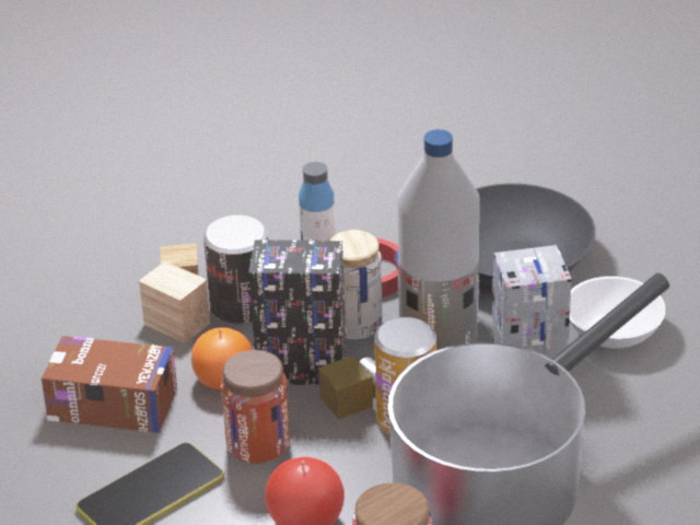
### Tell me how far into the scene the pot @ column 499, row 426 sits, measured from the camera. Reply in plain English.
The camera is separated from the pot @ column 499, row 426 by 7 feet.

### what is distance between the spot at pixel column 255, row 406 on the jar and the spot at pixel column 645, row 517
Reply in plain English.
Measured in 3D, the distance from the spot at pixel column 255, row 406 on the jar to the spot at pixel column 645, row 517 is 1.4 feet.

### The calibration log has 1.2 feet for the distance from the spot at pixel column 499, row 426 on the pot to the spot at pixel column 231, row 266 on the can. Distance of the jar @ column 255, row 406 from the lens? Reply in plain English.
The range from the camera to the jar @ column 255, row 406 is 6.8 feet.

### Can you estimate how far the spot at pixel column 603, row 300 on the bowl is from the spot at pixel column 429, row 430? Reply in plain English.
As the crow flies, the spot at pixel column 603, row 300 on the bowl to the spot at pixel column 429, row 430 is 1 foot.

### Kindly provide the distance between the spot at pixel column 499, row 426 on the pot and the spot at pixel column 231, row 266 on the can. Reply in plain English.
Between the spot at pixel column 499, row 426 on the pot and the spot at pixel column 231, row 266 on the can, the distance is 1.2 feet.

